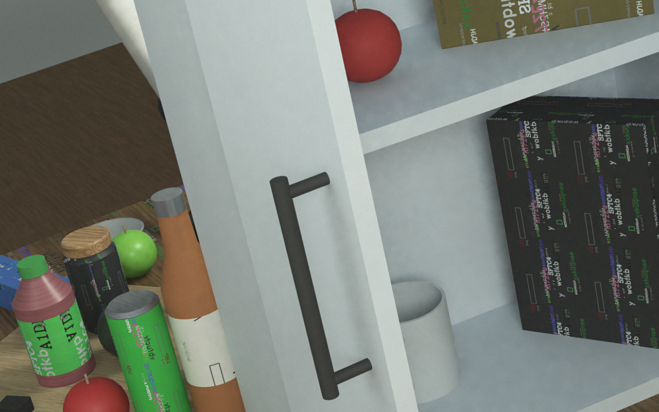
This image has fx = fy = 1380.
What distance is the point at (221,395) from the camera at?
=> About 1327 millimetres from the camera.
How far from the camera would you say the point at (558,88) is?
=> Maybe 1346 millimetres.
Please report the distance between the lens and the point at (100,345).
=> 1538 millimetres or so.
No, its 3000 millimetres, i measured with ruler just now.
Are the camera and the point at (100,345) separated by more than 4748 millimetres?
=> No
